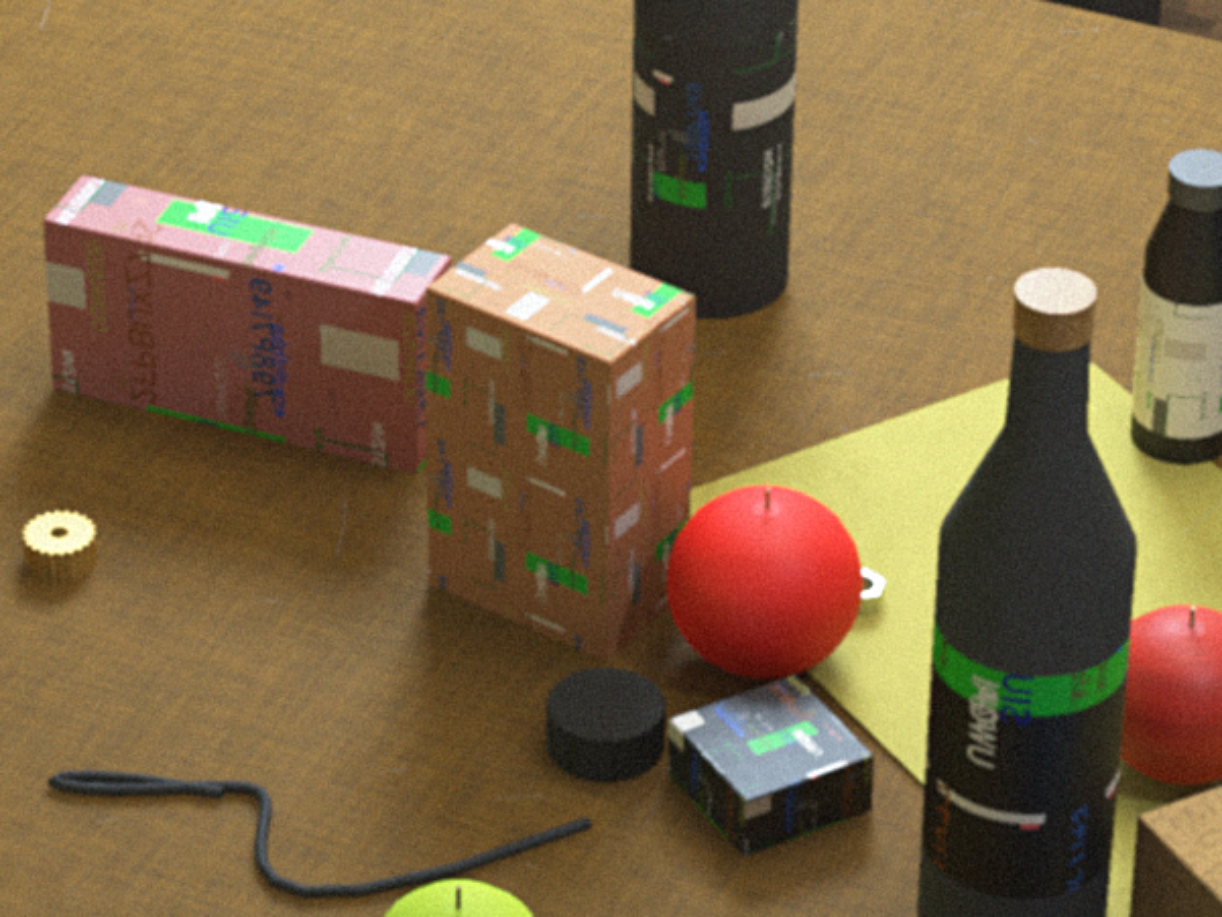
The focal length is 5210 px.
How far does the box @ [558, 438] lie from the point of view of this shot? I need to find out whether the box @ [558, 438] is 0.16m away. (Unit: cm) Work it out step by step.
Physical size ≈ 11.2 cm
Endpoints: (428, 440), (690, 446)
Apparent size = √((690 − 428)² + (446 − 440)²) = 262 px
Distance = focal length × physical size ÷ apparent size = 5210 × 11.2 ÷ 262 = 222.7 cm
